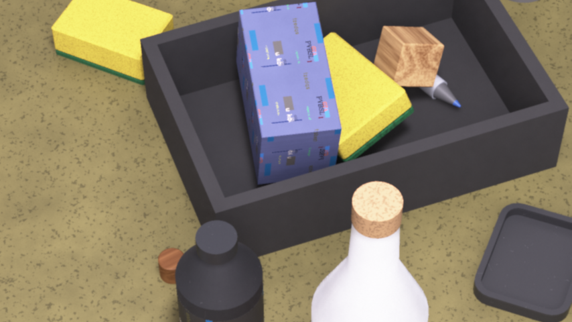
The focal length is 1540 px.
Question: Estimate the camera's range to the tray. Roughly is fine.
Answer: 4 ft.

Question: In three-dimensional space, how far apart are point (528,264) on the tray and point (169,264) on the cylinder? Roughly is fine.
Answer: 1 ft.

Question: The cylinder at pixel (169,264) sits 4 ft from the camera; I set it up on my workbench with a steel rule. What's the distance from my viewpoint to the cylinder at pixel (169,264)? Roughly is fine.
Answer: 4 ft.

